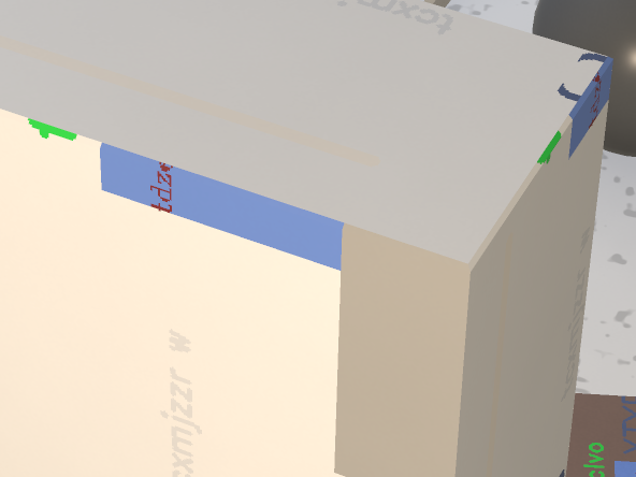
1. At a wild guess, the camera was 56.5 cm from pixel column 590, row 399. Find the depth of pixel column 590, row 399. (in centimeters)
65.2
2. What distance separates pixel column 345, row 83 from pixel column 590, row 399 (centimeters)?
22
